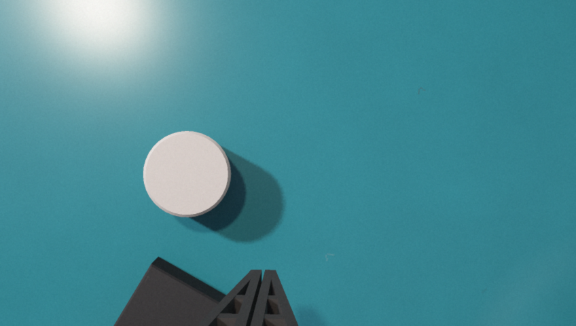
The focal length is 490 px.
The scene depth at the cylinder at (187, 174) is 7.9 inches.
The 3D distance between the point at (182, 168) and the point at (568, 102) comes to 7.5 inches.
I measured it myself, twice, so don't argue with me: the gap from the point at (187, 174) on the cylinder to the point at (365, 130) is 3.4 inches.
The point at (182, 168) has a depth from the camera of 7.9 inches.
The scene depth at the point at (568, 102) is 9.6 inches.
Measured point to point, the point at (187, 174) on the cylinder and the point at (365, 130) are 3.4 inches apart.
